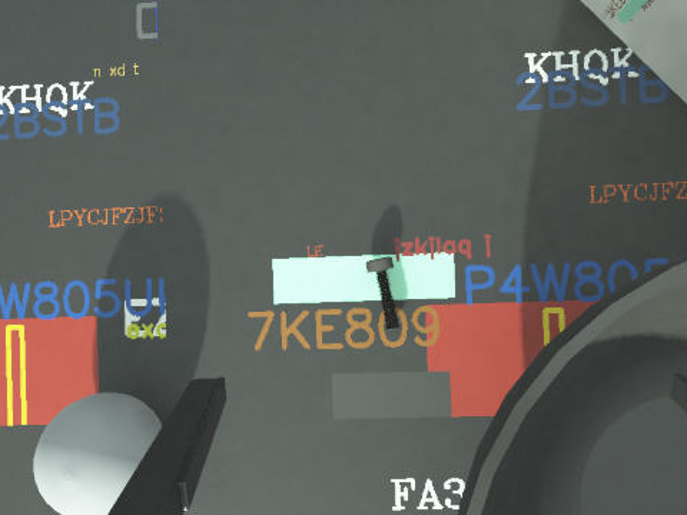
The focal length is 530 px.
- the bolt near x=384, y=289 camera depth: 18 centimeters
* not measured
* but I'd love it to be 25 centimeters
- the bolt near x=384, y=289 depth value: 18 centimeters
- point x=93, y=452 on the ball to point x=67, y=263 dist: 7 centimeters
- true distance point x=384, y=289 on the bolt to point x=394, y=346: 2 centimeters
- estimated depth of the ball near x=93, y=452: 16 centimeters
